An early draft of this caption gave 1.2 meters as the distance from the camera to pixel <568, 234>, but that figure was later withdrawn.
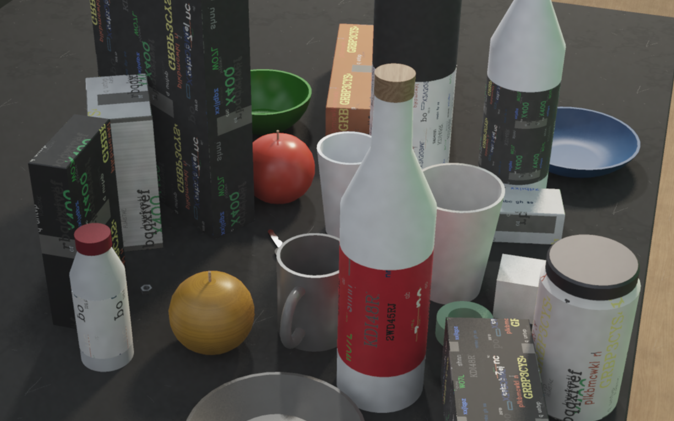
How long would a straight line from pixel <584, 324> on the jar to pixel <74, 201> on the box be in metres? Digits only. 0.44
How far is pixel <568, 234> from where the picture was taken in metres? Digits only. 1.185
